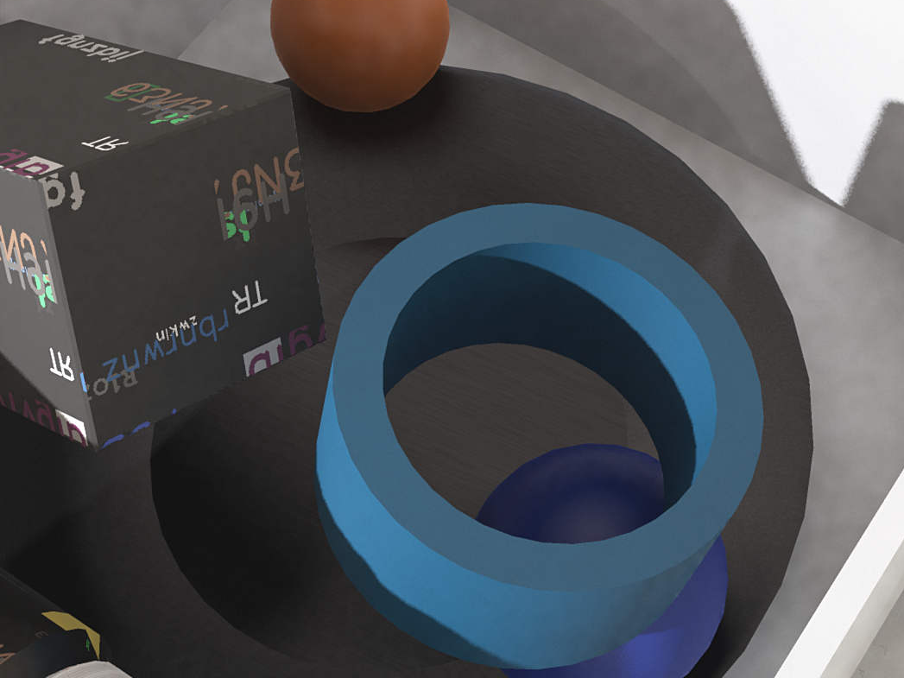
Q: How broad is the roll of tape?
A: 0.095 meters
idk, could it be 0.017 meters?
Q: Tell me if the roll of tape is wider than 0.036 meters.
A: yes
